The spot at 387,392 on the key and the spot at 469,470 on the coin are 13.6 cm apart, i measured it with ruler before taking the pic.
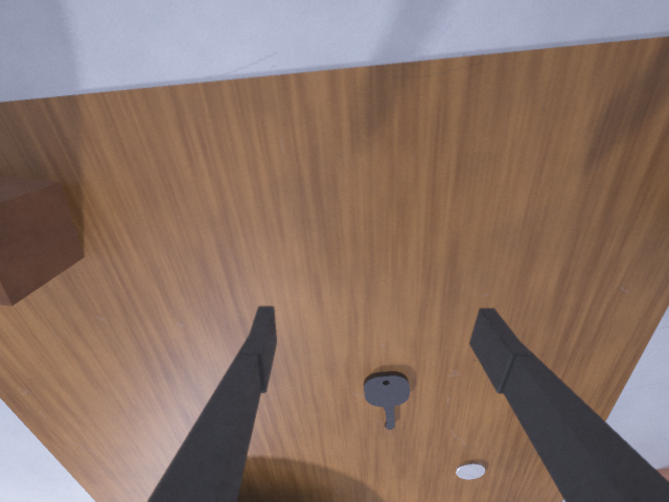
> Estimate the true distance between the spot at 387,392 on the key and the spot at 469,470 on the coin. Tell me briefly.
13.6 cm
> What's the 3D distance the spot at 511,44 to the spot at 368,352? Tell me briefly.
Straight line: 18.8 cm.
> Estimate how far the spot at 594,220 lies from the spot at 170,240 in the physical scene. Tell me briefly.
I get 23.4 cm.
